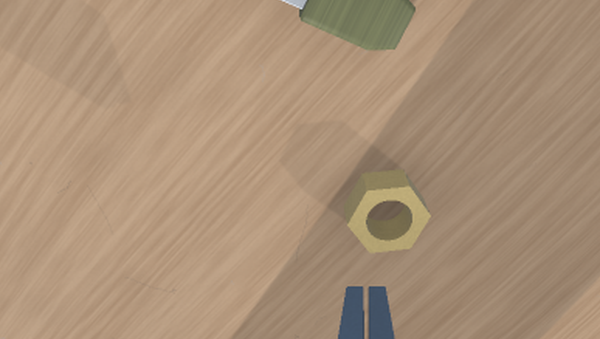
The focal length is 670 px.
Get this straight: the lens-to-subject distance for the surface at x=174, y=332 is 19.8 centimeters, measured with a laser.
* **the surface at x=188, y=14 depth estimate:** 15.5 centimeters
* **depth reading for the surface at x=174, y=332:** 19.8 centimeters
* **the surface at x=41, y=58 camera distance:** 15.8 centimeters
